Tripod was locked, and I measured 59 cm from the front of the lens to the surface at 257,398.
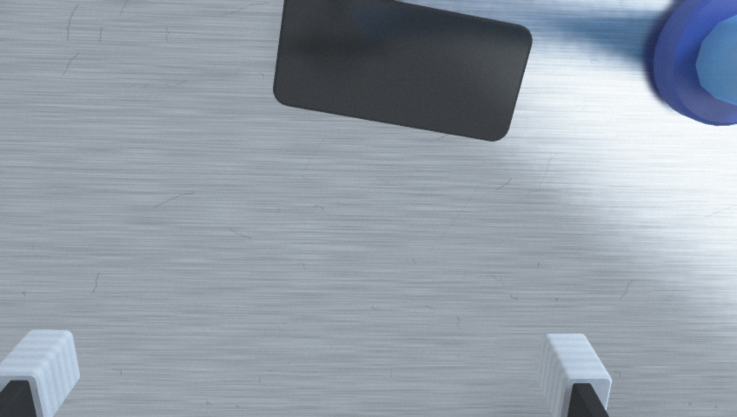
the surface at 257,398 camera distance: 59 cm
